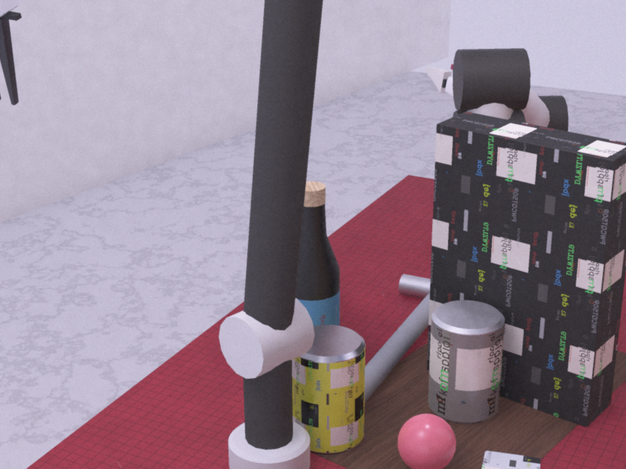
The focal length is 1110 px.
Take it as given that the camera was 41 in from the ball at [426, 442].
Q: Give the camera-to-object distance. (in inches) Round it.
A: 41 in
